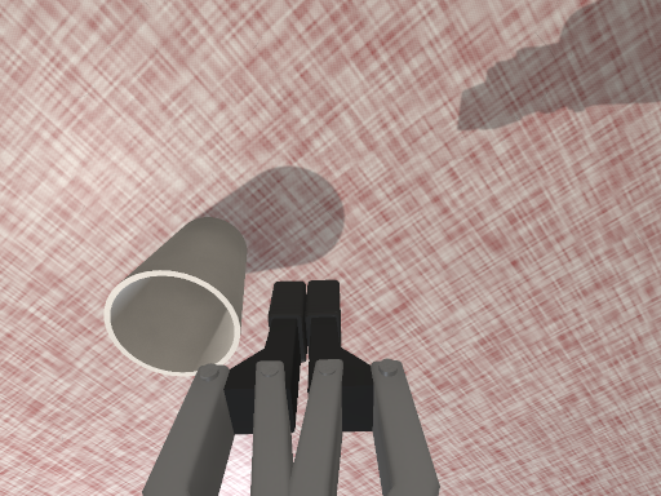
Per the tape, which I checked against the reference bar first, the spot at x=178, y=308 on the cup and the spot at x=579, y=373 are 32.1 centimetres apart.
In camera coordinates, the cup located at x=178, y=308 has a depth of 25.7 centimetres.
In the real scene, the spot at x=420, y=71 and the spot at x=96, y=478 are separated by 45.6 centimetres, point to point.
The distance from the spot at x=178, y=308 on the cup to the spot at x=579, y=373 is 32.1 centimetres.
